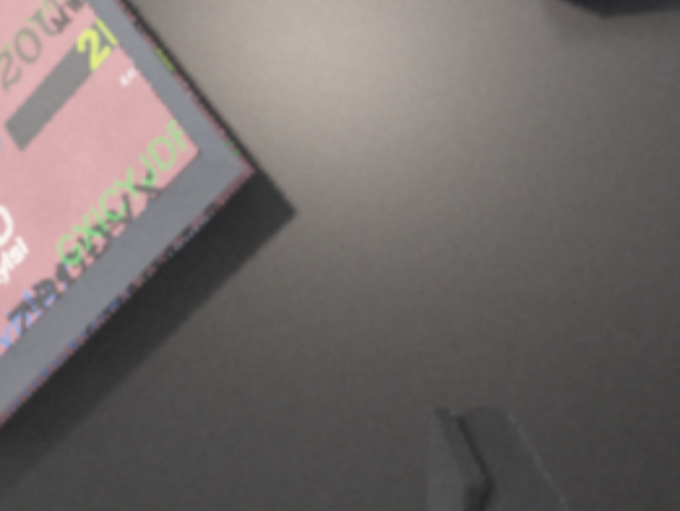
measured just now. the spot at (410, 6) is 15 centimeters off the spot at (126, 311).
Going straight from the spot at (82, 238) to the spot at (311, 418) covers 9.8 centimeters.
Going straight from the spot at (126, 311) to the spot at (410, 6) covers 15 centimeters.
